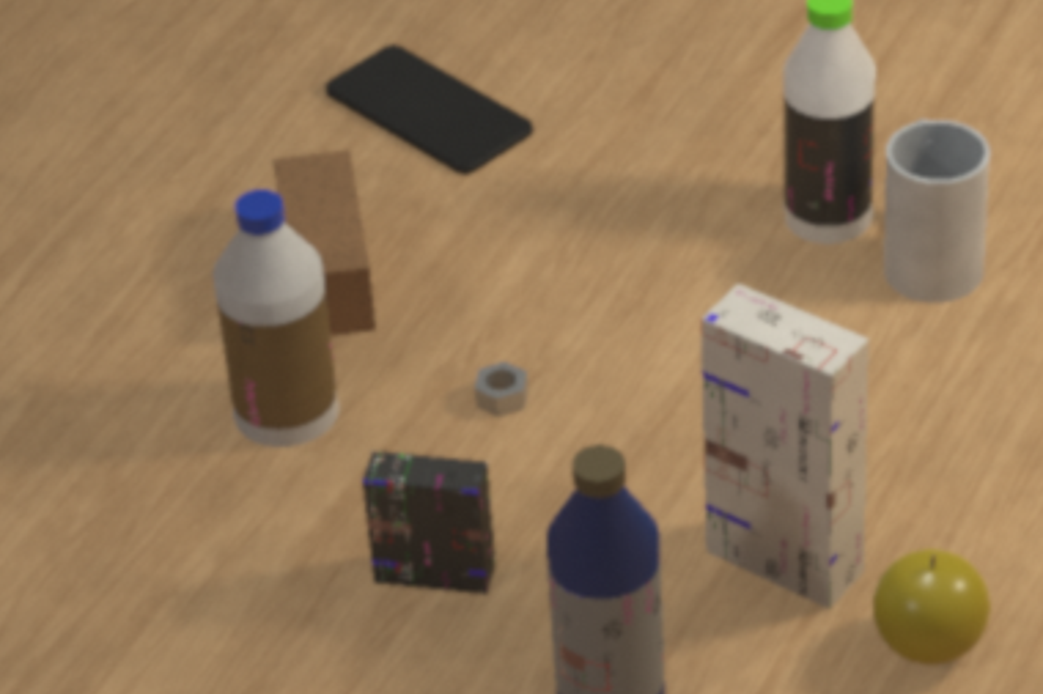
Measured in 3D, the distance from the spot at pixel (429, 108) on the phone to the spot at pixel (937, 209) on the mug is 0.42 m.
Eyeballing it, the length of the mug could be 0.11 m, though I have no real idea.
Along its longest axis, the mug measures 0.12 m.
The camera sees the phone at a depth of 2.51 m.
